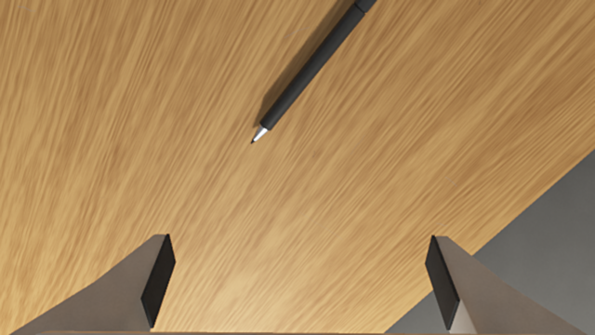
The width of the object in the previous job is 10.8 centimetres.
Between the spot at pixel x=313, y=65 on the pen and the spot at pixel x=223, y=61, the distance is 4.7 centimetres.
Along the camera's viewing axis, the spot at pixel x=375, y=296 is 30.7 centimetres out.
